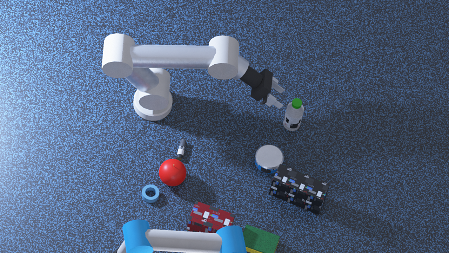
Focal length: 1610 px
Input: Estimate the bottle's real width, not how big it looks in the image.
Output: 0.05 m
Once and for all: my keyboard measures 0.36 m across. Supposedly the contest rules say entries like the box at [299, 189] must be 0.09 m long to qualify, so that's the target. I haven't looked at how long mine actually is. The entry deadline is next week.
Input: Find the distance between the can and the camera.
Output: 4.79 m
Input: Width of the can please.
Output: 0.08 m
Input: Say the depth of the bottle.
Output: 4.82 m
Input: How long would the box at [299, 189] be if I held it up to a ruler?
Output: 0.16 m
